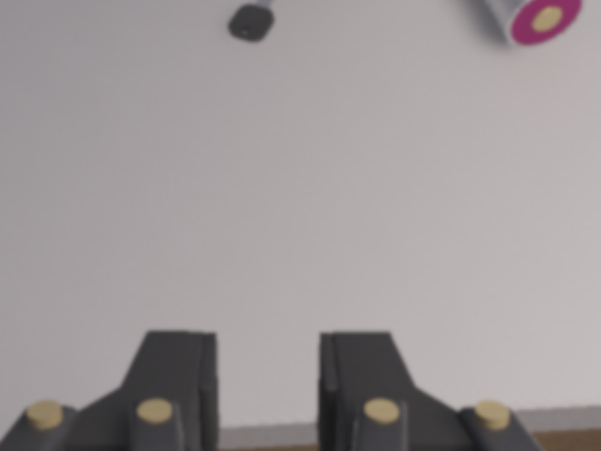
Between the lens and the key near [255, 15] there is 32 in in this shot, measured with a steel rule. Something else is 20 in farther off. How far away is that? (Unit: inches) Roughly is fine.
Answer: 52 in
